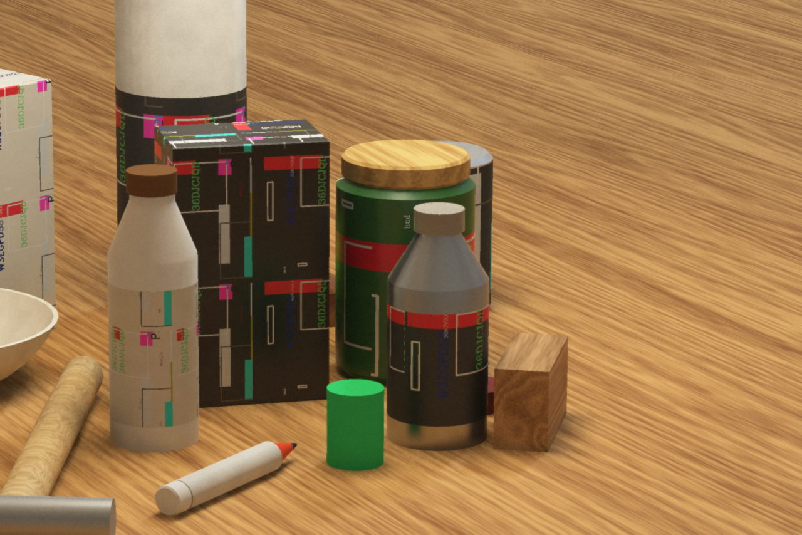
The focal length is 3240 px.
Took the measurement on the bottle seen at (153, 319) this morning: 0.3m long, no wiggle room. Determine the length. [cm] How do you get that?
Actual size = 30.0 cm (given)
So the length is 30.0 cm.
